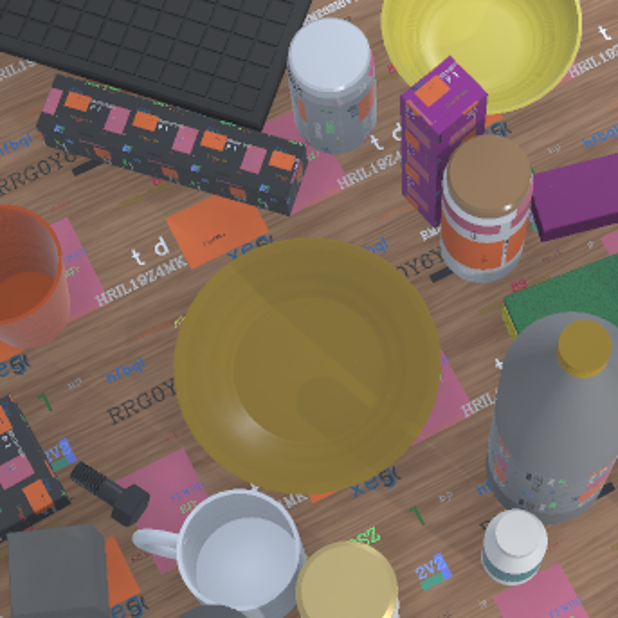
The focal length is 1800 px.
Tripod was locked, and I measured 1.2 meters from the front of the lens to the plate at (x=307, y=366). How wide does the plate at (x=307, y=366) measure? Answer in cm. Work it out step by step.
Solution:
Depth = 120.0 cm (your figure)
Edges: (173, 365), (440, 365)
Size in pixels = 440 − 173 = 267 px
Physical size = depth × size in pixels / focal length = 120.0 × 267 / 1800 = 17.8 cm
